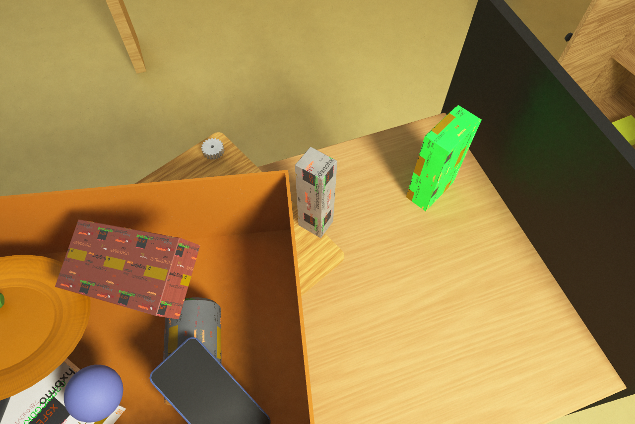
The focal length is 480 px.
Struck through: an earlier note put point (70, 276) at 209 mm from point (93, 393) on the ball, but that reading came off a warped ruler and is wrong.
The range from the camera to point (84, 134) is 1874 mm.
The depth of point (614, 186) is 606 mm.
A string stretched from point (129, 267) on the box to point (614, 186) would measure 608 mm.
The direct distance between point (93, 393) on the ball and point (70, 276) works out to 147 mm.
